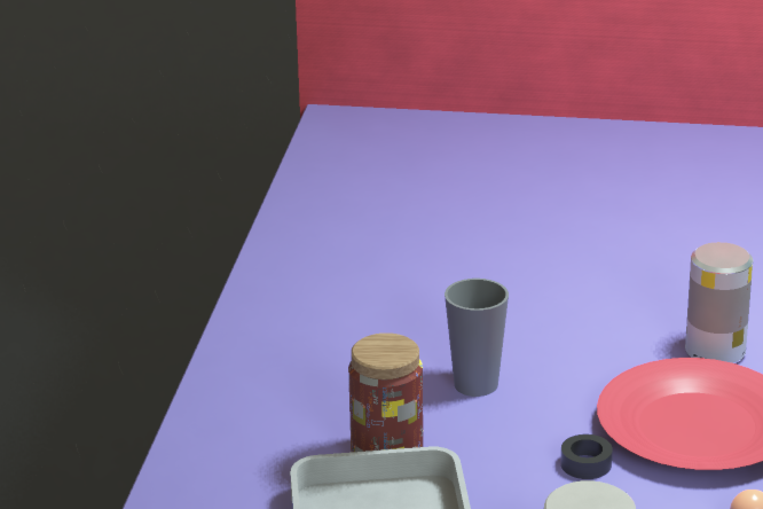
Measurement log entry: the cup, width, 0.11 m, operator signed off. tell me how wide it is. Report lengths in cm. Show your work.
Physical size ≈ 11.0 cm (your figure)
No estimate is needed, so the answer is 11.0 cm.
